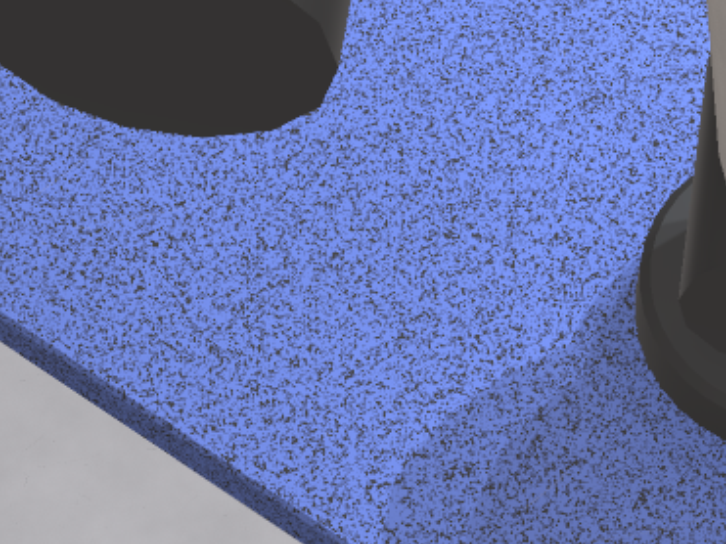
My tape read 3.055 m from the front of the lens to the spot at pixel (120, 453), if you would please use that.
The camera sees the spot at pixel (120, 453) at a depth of 3.055 m.
